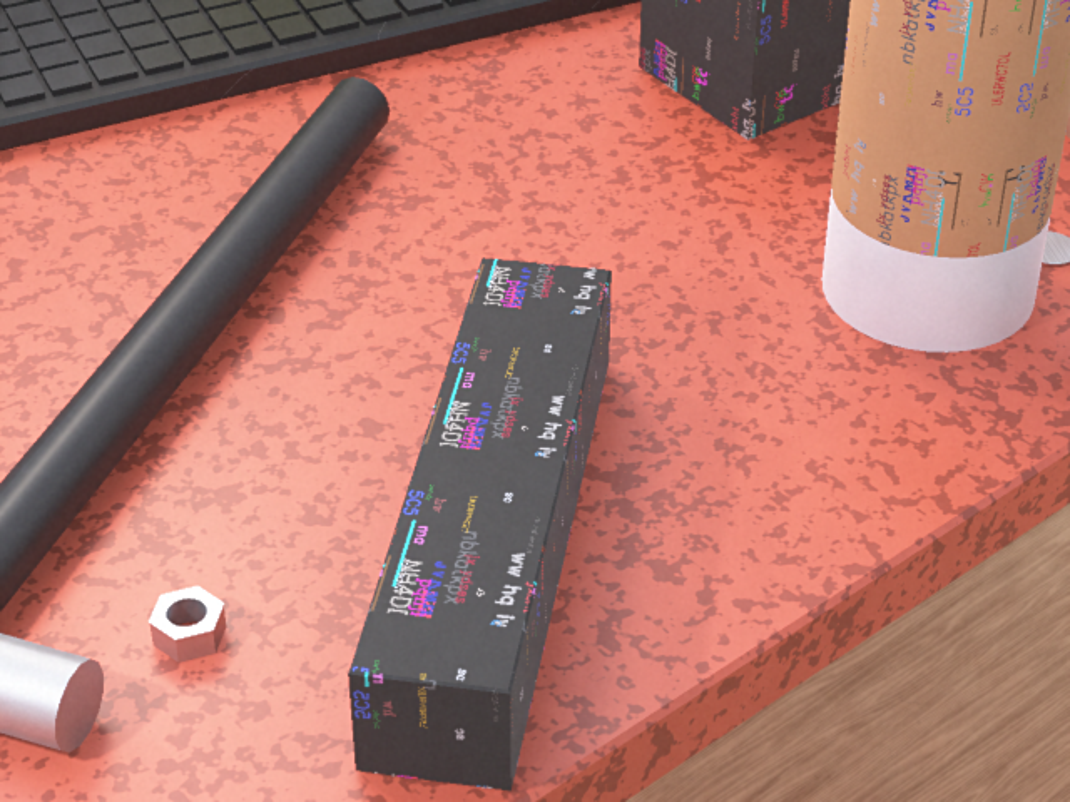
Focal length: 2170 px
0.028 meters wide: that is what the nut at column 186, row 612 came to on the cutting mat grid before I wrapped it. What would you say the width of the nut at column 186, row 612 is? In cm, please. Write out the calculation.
Real span = 2.8 cm (from the question)
There's nothing to calculate: the width is 2.8 cm.
